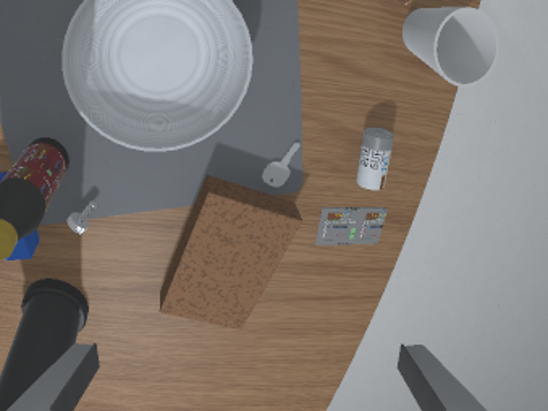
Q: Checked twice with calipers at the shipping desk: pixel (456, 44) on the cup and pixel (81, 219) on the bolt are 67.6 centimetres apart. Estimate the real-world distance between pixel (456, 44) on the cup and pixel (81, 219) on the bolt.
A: 67.6 centimetres
